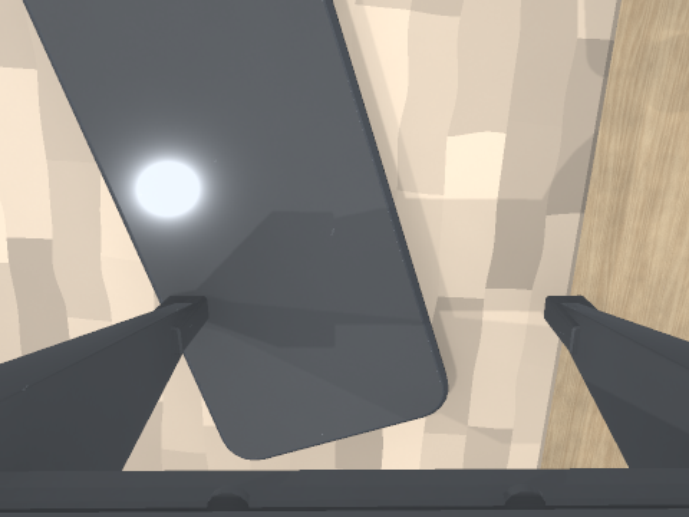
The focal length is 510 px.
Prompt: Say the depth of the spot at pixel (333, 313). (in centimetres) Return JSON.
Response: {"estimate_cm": 13.9}

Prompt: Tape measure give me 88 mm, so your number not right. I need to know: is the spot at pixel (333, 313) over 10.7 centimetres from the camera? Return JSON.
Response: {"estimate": false}

